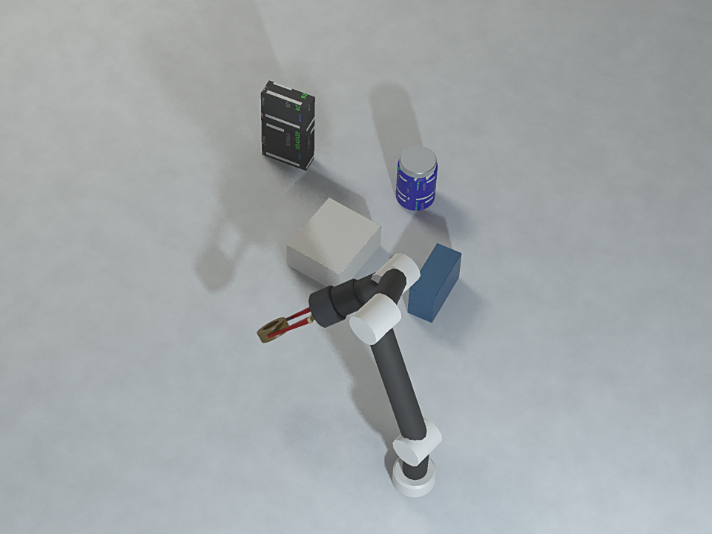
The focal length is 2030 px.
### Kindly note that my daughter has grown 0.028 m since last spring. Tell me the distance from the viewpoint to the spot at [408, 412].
Depth: 3.33 m.

